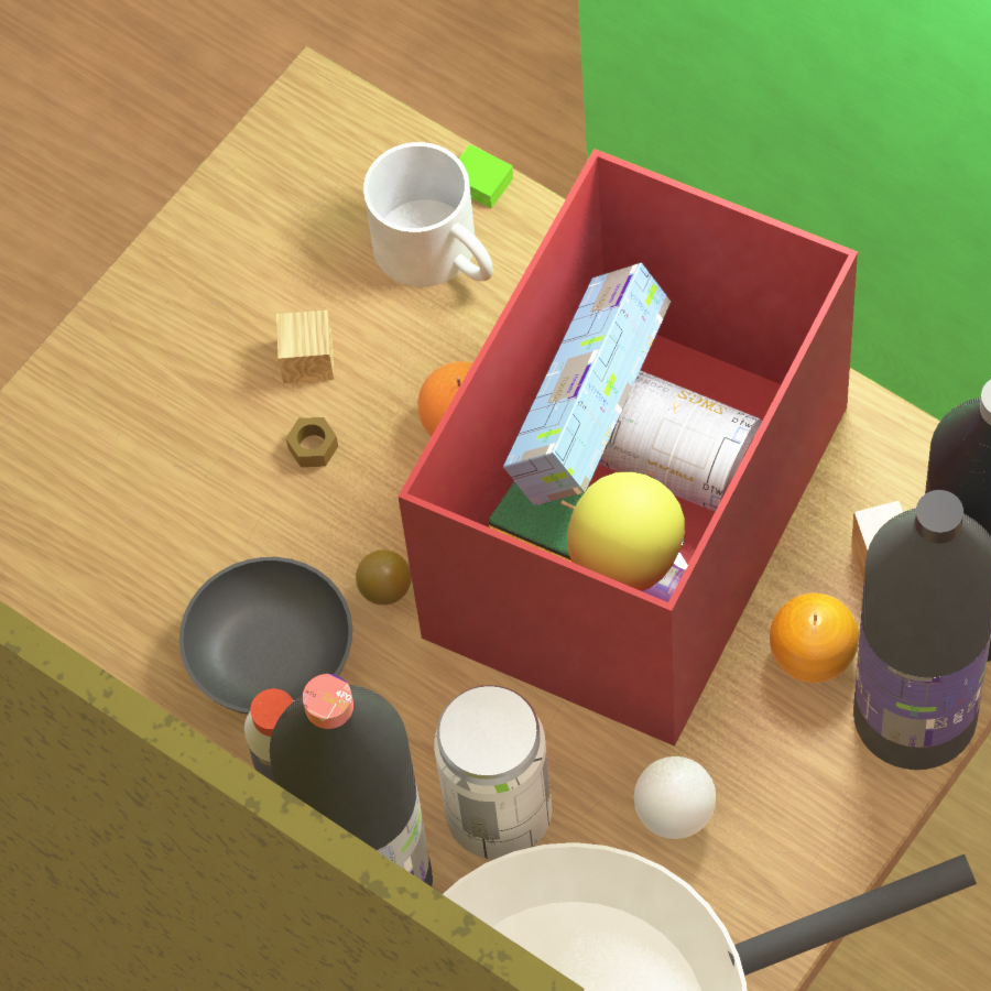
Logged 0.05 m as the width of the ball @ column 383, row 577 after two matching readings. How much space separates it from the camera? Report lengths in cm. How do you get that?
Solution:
Actual span ≈ 5.0 cm (given)
Edge pixels: (363, 557), (402, 596)
Span in the image = sqrt((402 - 363)^2 + (596 - 557)^2) = 55 px
Focal length ≈ 3640 px
Distance = focal length * actual span / span in the image = 3640 * 5.0 / 55 = 330.9 cm
